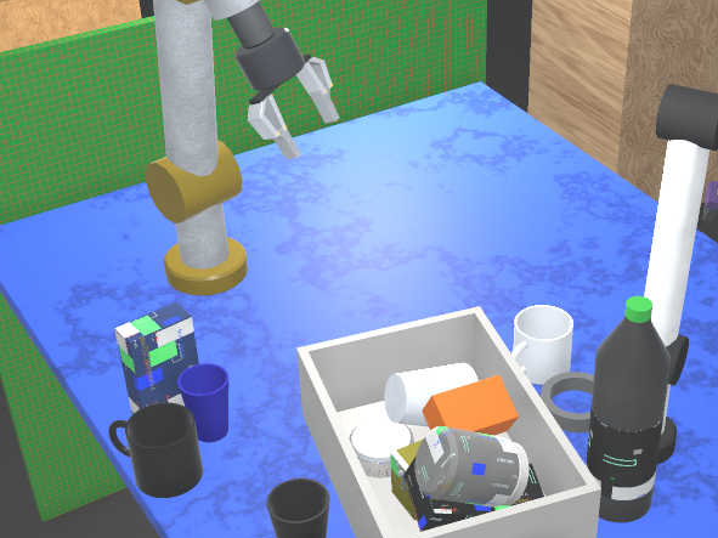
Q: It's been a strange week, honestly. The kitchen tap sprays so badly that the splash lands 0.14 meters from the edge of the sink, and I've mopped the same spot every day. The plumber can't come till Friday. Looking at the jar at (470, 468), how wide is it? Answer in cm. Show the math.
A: Distance from the camera: about 144.7 cm
Endpoints: (466, 502), (477, 433)
Size in pixels = sqrt((477 - 466)^2 + (502 - 433)^2) = 70 px
Focal length: about 1270 px
Physical size = distance from the camera * size in pixels / focal length = 144.7 * 70 / 1270 = 8.0 cm
